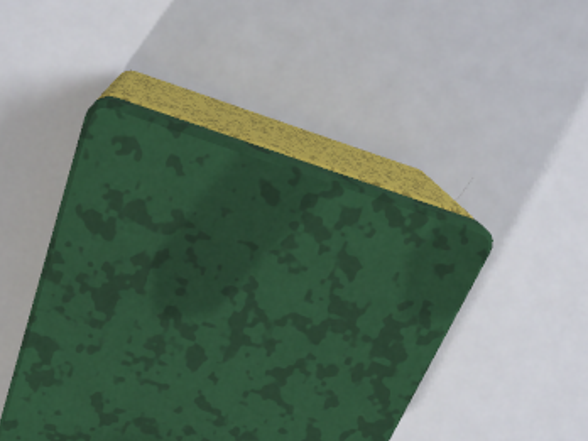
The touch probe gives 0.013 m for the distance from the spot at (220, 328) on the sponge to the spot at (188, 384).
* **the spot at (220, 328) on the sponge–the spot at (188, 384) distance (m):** 0.013
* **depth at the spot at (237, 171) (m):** 0.111
